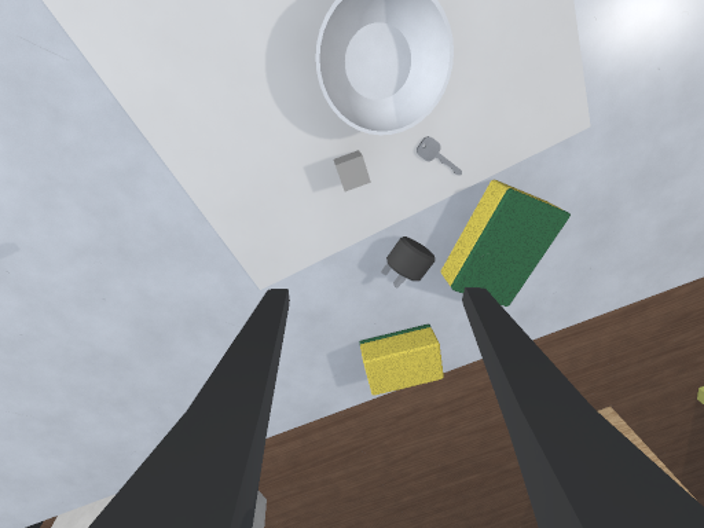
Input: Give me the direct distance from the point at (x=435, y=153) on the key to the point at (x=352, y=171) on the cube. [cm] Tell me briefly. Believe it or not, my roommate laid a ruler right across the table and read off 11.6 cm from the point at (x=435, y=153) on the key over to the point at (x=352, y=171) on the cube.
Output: 11.6 cm, going by the figure you gave.
